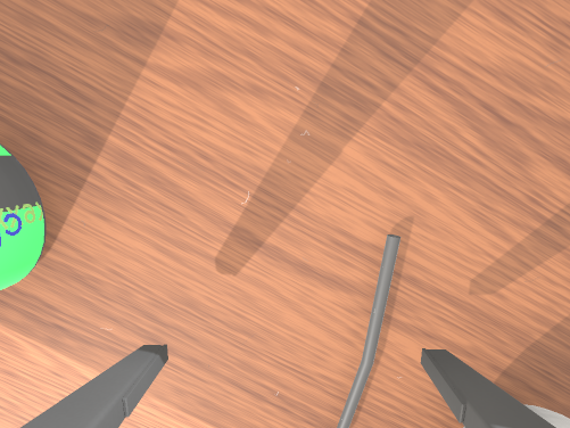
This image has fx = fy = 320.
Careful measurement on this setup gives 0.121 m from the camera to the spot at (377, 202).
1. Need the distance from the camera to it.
0.121 m.
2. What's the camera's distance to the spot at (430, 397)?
0.133 m.
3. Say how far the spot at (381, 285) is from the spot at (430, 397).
0.06 m.
